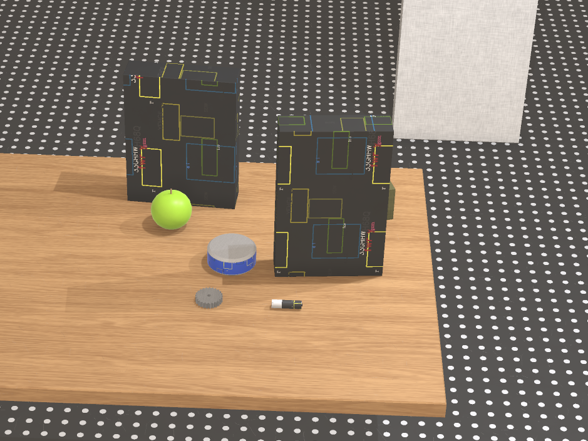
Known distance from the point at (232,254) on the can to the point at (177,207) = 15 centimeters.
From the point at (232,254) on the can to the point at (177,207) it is 15 centimeters.
